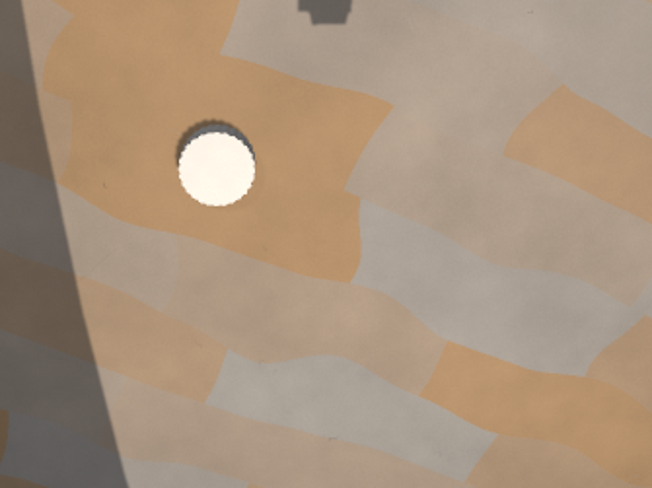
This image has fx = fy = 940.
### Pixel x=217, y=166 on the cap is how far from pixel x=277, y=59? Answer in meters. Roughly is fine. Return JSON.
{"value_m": 0.05}

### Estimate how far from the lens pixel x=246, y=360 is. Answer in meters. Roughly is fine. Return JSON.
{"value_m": 0.45}

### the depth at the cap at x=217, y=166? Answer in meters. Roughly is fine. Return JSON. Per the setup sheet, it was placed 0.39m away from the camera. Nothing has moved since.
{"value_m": 0.39}

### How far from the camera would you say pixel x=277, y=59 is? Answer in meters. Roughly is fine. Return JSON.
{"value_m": 0.39}

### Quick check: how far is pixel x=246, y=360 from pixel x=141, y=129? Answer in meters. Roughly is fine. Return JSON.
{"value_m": 0.12}

